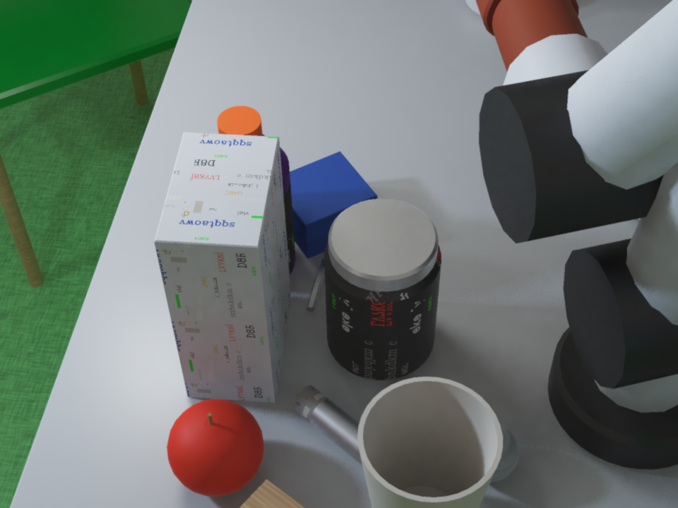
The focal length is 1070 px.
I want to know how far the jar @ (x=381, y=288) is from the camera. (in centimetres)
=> 69 cm
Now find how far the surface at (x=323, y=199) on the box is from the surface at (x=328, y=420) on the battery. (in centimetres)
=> 19 cm
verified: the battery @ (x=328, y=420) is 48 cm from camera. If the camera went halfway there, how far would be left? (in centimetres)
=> 24 cm
